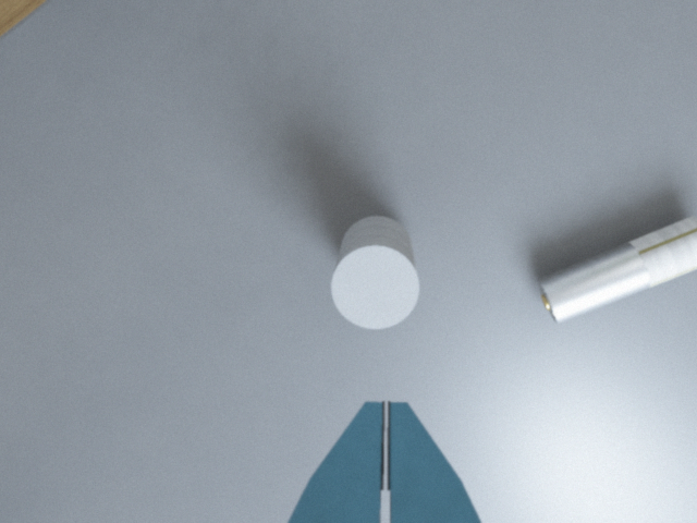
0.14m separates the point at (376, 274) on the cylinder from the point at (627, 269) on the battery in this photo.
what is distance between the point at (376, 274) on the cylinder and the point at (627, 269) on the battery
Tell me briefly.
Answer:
0.14m, going by the figure you gave.
